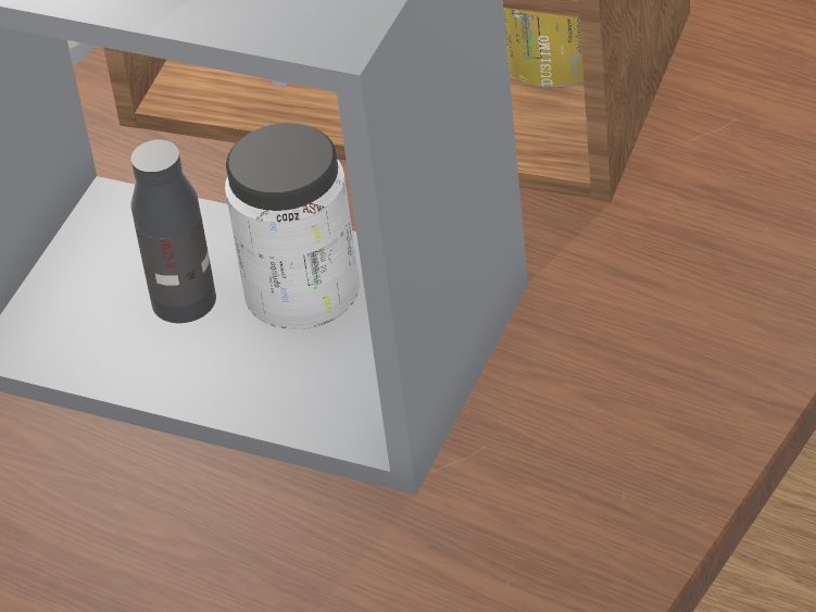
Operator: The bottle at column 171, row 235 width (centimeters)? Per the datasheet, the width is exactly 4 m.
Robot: It looks closer to 4 cm, so I'd double-check that 4 m.
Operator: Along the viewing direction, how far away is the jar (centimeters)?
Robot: 180 cm
